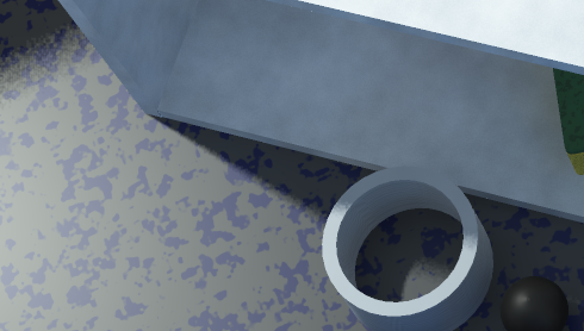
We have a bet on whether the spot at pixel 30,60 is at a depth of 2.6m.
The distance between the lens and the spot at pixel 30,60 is 2m.
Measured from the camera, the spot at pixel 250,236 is 1.9m away.
